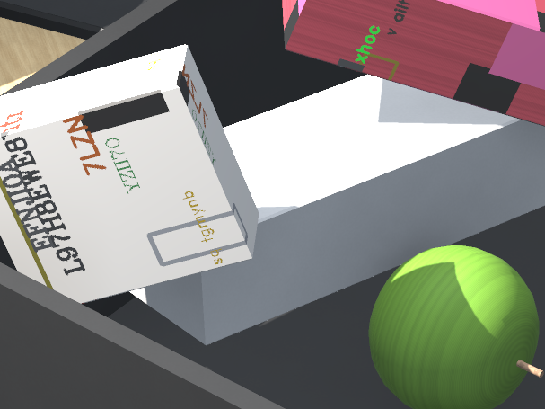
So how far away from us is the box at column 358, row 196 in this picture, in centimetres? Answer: About 112.9 centimetres
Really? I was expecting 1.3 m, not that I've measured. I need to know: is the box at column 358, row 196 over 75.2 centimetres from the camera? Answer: Yes
